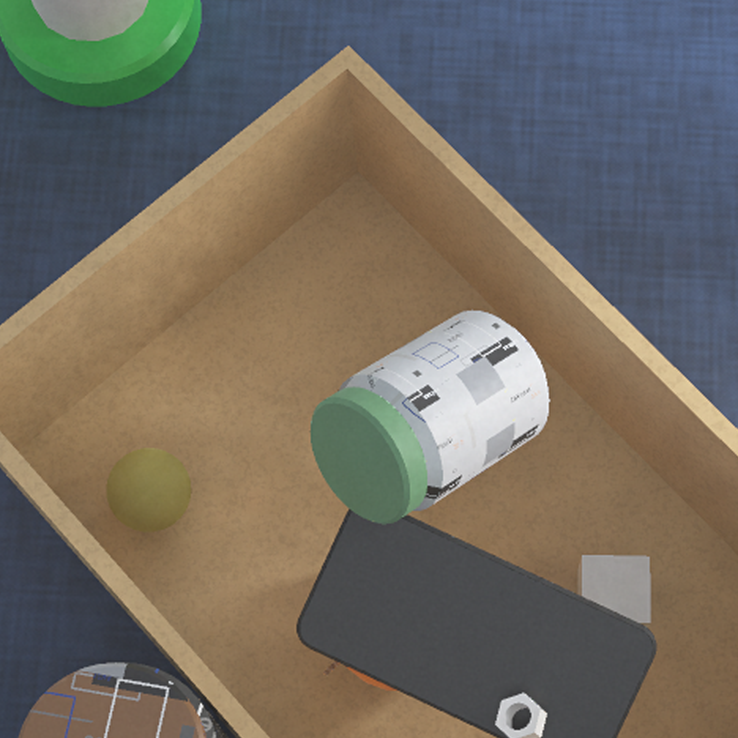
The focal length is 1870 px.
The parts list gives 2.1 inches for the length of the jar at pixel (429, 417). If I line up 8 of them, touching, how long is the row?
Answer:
16.8 inches
